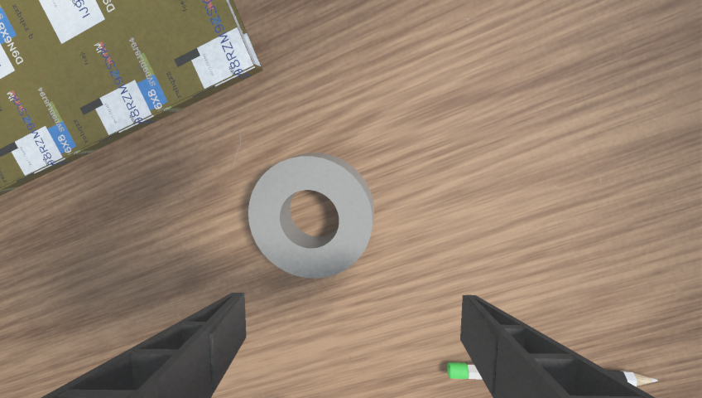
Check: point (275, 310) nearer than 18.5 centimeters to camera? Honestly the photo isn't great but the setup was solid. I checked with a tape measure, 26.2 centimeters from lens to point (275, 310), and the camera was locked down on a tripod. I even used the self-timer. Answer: No.
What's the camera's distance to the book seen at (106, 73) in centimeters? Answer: ~22.1 centimeters.
